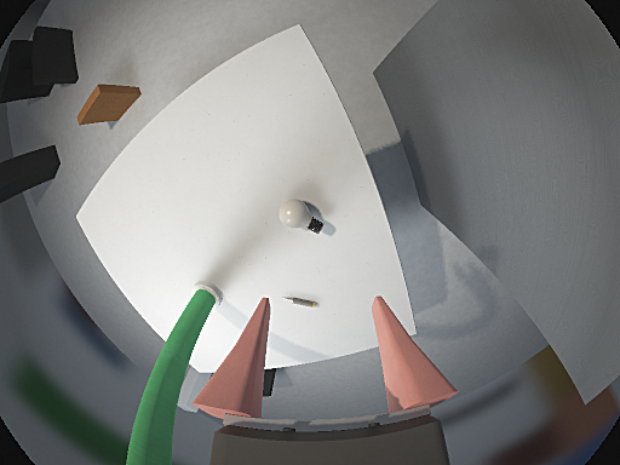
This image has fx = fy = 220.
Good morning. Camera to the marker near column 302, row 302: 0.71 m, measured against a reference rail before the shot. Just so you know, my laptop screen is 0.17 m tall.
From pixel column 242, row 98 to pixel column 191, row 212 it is 0.362 m.
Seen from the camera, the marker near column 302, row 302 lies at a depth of 0.71 m.
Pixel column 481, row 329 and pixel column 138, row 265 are 3.904 m apart.
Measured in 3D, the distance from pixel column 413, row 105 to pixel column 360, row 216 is 0.907 m.
